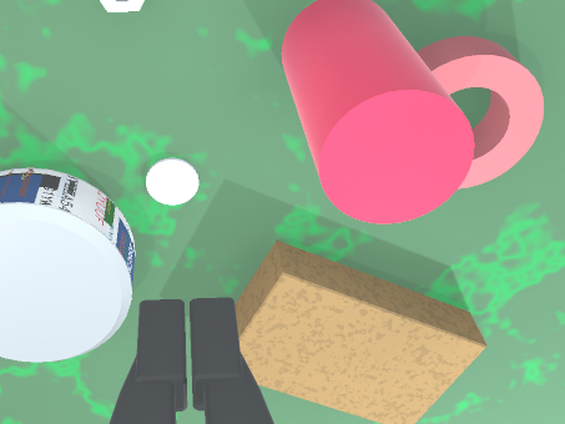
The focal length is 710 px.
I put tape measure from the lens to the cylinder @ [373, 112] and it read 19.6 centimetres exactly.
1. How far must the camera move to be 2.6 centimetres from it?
17 centimetres
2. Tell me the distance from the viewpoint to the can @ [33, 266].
27.2 centimetres
